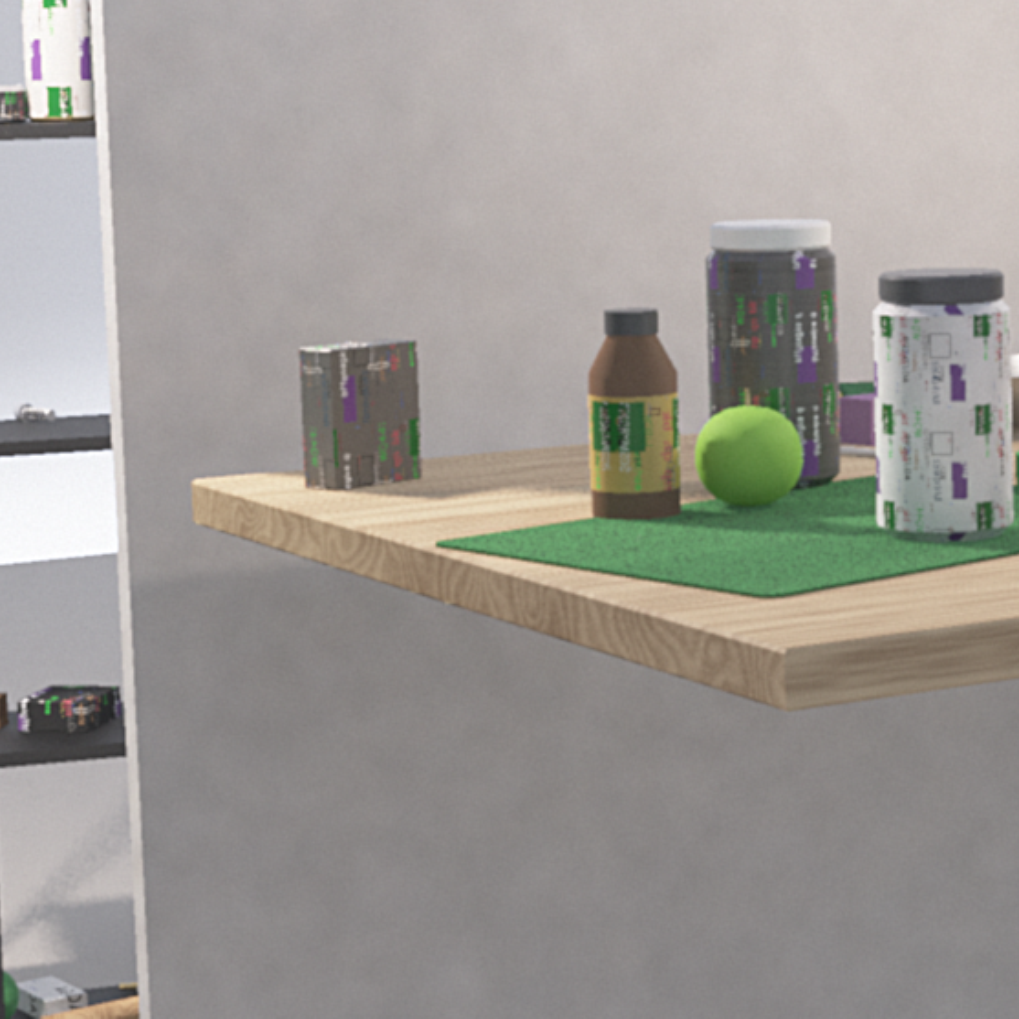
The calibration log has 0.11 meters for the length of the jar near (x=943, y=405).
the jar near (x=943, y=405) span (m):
0.11
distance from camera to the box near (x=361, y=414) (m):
1.52
